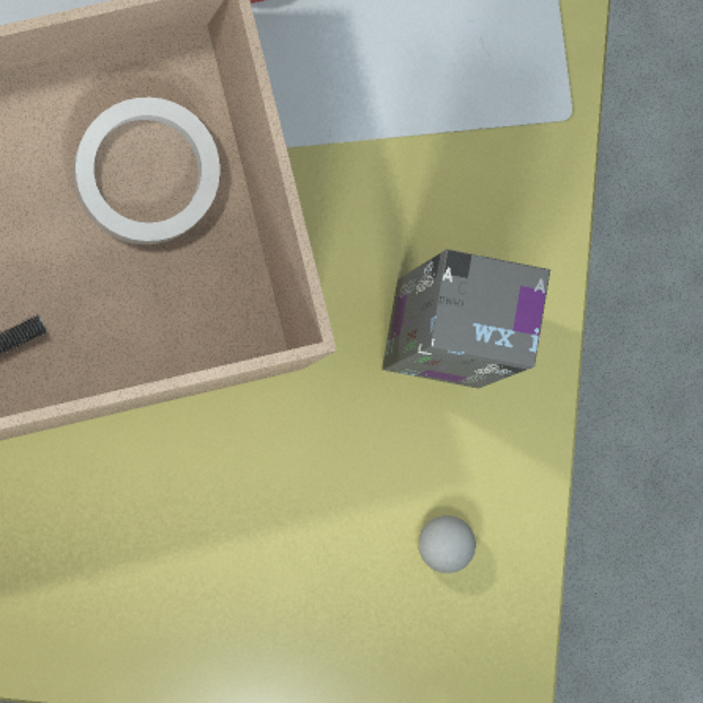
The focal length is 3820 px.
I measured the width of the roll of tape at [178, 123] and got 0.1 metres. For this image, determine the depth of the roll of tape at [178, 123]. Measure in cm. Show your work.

True size: about 10.0 cm (as stated)
Opposite edges: (94, 222), (197, 120)
Apparent size = sqrt((197 - 94)^2 + (222 - 120)^2) = 145 px
Depth = focal length * true size / apparent size = 3820 * 10.0 / 145 = 263.4 cm
